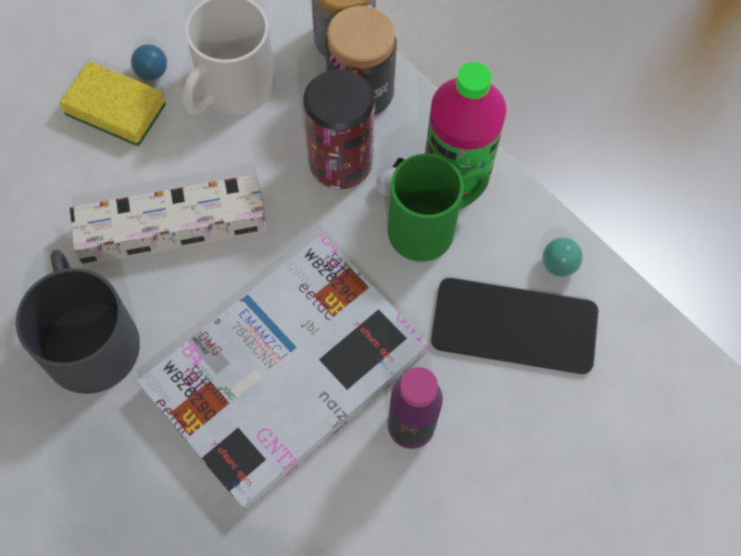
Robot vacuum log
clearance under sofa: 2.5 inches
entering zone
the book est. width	6.1 inches.
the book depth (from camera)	36.1 inches.
